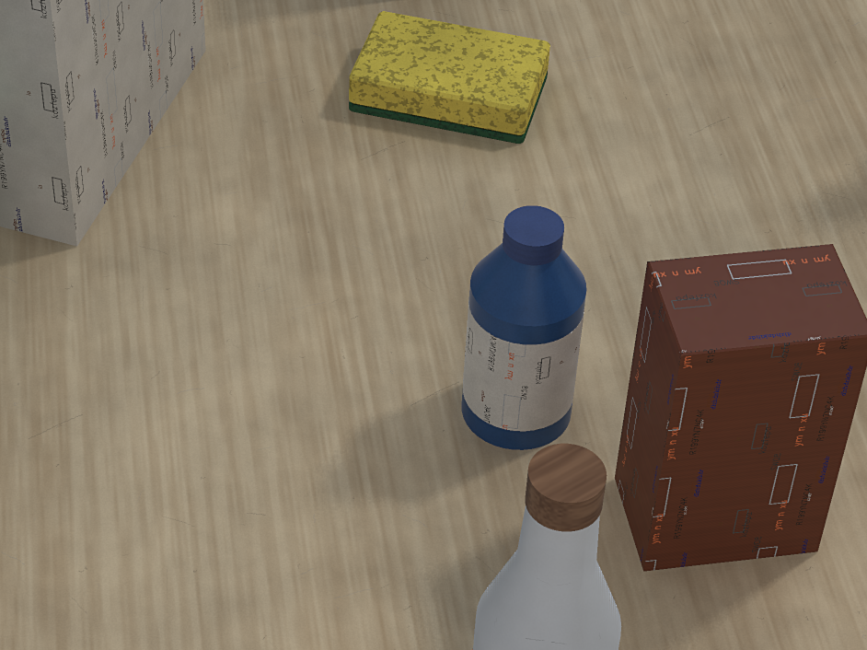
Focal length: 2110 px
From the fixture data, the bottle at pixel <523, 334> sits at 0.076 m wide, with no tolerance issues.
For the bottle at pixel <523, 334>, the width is 0.076 m.
